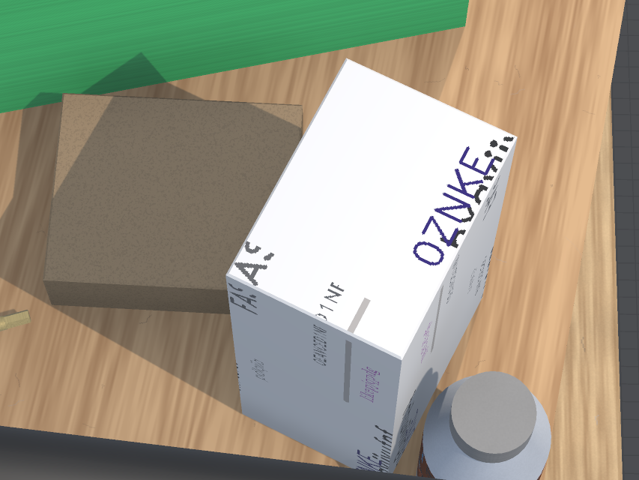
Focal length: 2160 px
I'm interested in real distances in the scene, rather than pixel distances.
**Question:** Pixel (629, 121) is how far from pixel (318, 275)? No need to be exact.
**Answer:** 113 cm

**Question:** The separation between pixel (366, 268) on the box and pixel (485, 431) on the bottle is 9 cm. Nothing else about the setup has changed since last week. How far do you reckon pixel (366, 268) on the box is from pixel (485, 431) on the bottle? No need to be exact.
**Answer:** 9 cm

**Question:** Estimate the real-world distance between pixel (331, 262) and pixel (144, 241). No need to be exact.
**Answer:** 17 cm

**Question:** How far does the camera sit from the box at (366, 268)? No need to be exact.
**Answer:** 73 cm

